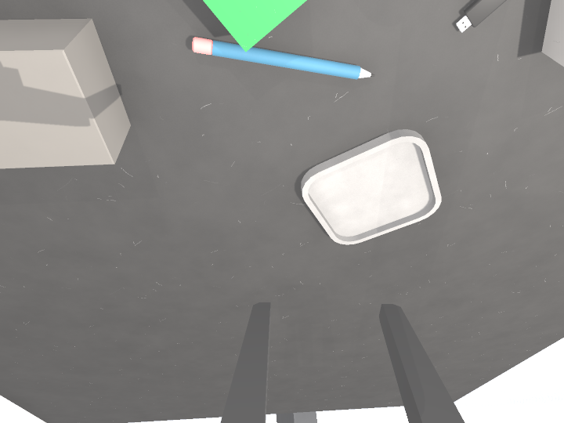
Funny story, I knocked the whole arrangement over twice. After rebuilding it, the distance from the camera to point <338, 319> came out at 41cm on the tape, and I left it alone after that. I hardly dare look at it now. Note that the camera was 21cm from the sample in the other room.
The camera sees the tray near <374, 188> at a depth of 25cm.
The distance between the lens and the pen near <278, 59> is 17cm.
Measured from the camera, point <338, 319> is 41cm away.
